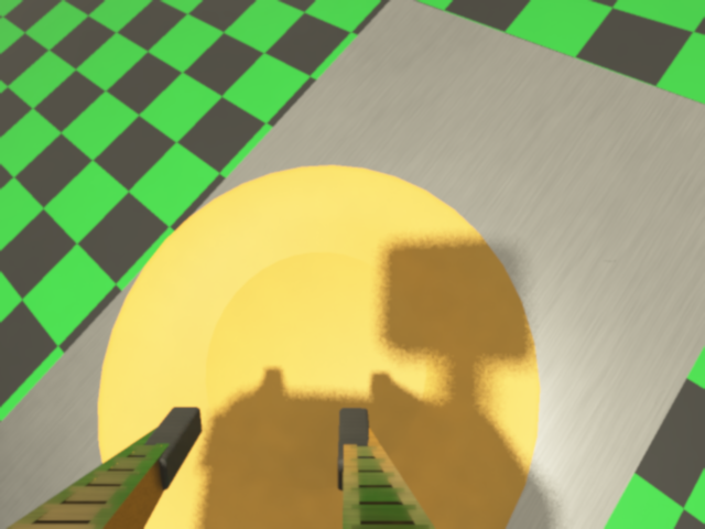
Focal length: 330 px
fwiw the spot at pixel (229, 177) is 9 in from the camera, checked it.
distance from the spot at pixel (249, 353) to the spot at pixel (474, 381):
5 in.
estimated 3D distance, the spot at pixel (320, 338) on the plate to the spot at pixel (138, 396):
4 in.
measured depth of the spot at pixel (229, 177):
9 in.
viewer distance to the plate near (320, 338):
7 in.
